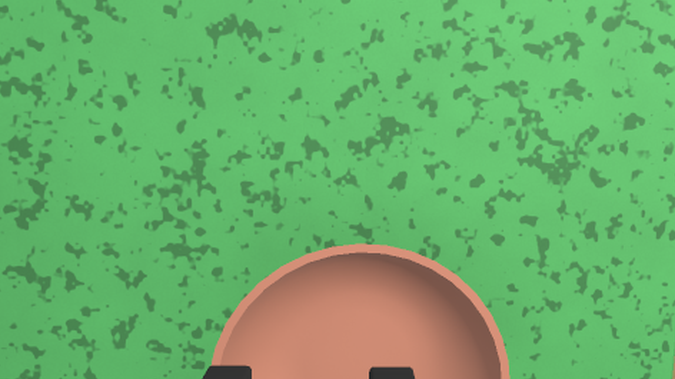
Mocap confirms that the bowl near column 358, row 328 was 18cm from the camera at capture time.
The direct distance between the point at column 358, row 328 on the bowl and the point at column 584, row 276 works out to 7.5cm.
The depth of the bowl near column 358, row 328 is 18cm.
